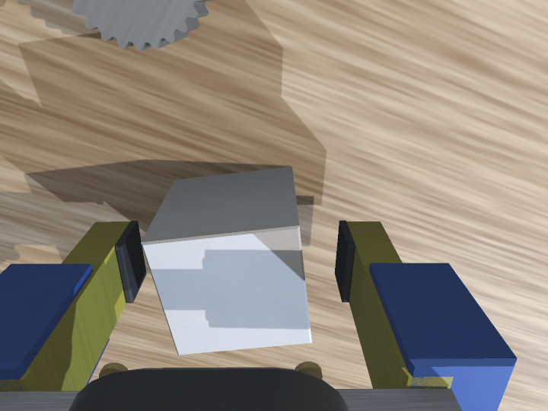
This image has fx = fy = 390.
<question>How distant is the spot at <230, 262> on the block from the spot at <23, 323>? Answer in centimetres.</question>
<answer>5 cm.</answer>
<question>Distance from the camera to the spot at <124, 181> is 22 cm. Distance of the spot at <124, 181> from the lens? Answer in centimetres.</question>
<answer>22 cm.</answer>
